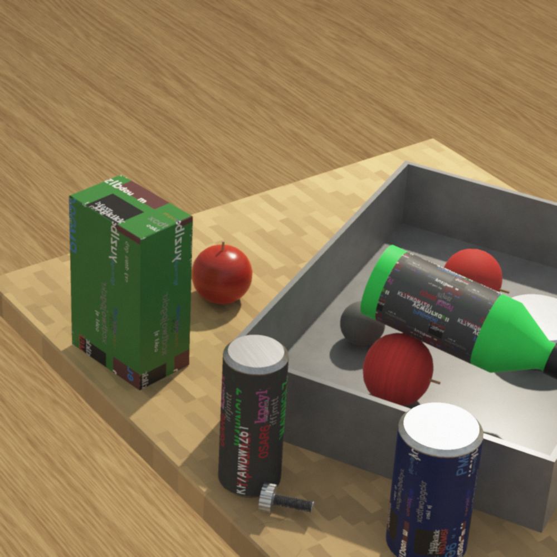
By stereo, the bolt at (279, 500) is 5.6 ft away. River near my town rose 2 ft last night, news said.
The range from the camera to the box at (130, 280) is 6 ft.
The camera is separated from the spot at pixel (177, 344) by 6.2 ft.
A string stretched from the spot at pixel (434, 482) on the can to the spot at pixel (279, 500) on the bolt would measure 0.6 ft.
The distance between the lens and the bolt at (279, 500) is 5.6 ft.
